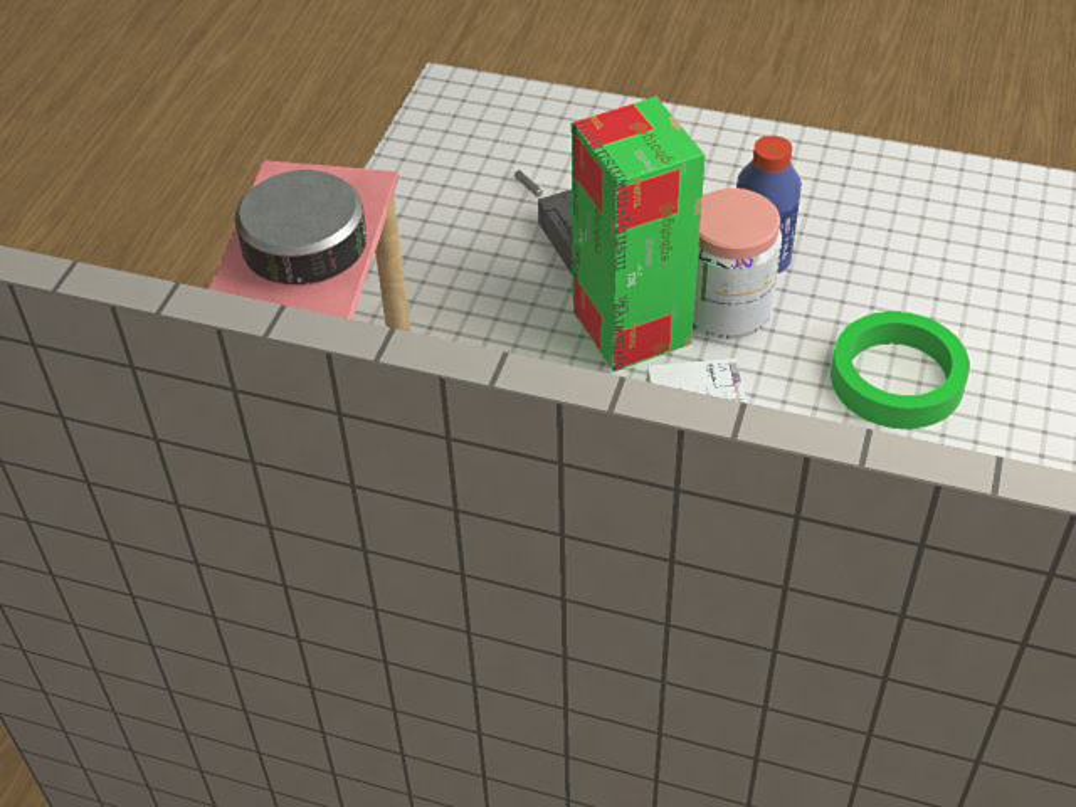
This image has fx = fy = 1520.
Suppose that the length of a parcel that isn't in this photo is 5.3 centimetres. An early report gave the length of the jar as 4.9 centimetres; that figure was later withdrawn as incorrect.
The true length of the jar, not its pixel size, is 11.4 centimetres.
